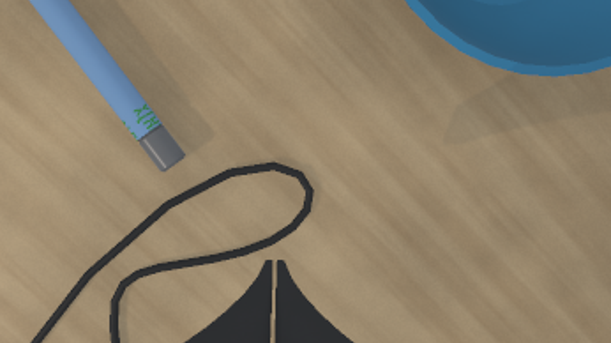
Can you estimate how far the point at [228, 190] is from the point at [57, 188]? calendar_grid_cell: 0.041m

about 0.063m

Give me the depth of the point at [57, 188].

about 0.169m

